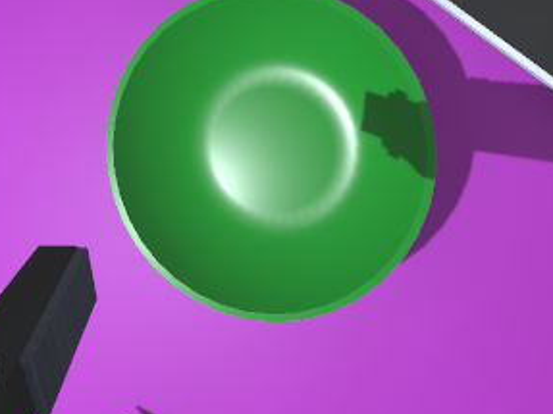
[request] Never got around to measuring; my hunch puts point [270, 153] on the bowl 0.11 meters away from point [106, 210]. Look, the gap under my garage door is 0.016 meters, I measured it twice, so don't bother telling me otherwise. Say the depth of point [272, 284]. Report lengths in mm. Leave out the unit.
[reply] 193
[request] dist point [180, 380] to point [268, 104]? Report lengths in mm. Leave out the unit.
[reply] 137
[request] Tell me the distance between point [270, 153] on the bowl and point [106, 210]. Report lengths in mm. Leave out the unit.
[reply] 86
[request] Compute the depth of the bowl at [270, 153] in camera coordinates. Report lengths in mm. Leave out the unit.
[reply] 194
